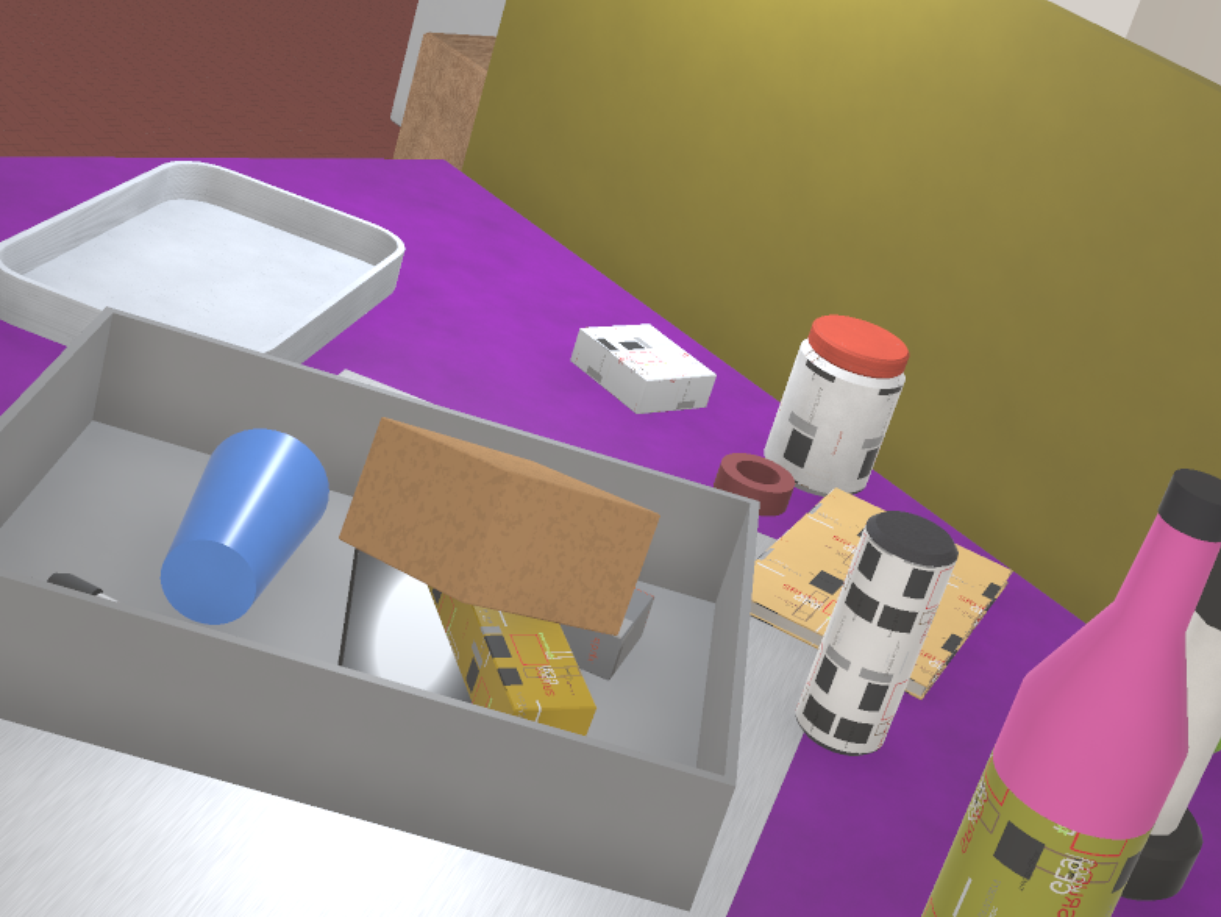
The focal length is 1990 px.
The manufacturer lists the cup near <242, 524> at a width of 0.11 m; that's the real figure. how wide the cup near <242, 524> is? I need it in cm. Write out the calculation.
Actual size ≈ 11.0 cm (as stated)
Answer: 11.0 cm
